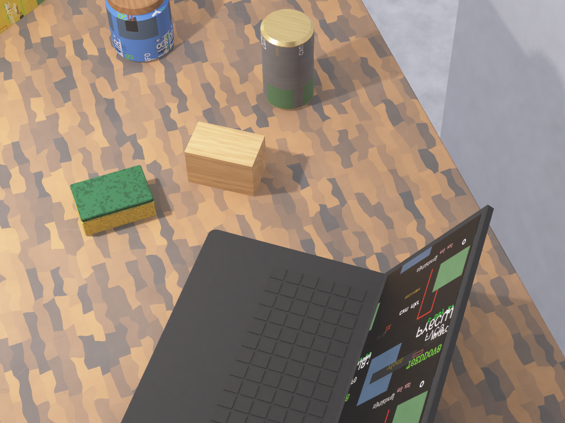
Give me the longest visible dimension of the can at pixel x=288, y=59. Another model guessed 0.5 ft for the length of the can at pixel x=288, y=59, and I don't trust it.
0.4 ft

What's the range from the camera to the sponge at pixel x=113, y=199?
4.5 ft

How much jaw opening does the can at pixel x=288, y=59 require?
0.2 ft

